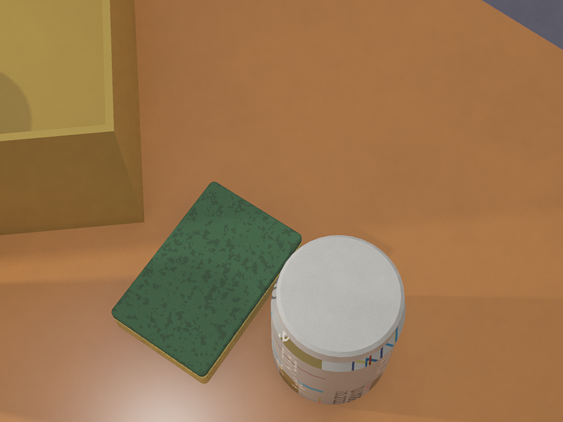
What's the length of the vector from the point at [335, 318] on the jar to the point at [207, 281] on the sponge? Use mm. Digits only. 115
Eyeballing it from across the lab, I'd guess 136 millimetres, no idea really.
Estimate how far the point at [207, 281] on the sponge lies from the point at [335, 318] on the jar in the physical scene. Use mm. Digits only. 115
